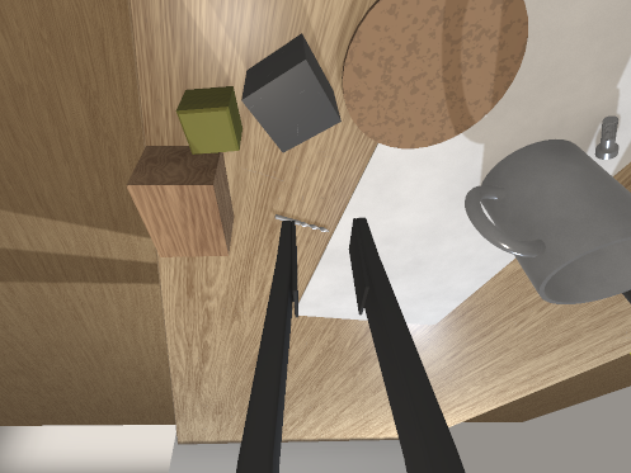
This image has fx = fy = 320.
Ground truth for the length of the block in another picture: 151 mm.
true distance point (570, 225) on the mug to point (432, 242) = 128 mm
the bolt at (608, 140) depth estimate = 223 mm
